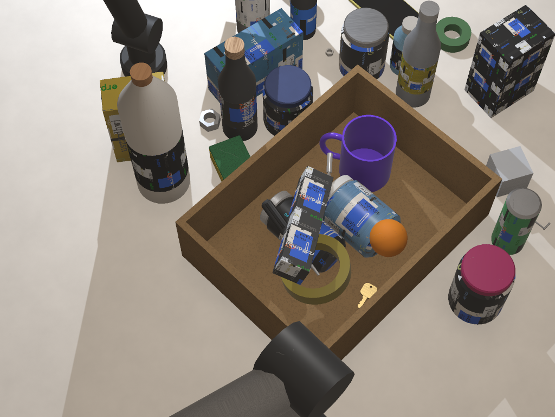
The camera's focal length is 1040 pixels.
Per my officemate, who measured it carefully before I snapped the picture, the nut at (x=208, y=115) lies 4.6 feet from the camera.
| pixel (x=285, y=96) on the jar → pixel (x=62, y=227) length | 1.1 feet |
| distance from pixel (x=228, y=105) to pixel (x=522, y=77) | 1.3 feet |
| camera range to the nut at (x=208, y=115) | 4.6 feet |
